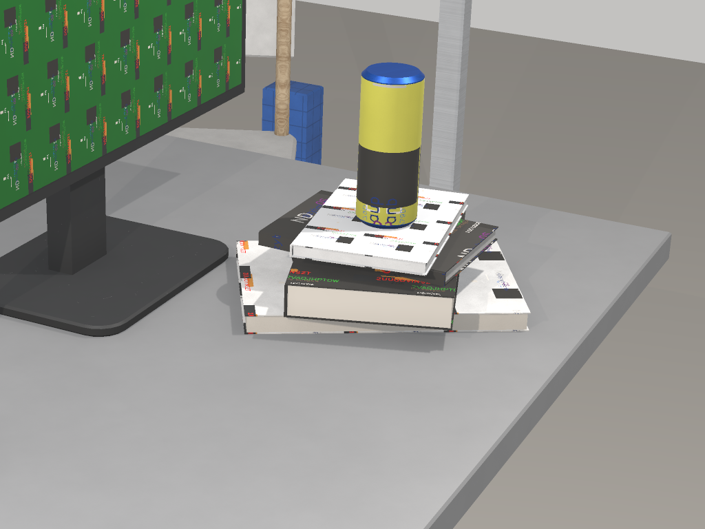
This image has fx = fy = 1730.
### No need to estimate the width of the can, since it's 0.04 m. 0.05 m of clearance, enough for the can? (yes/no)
Yes

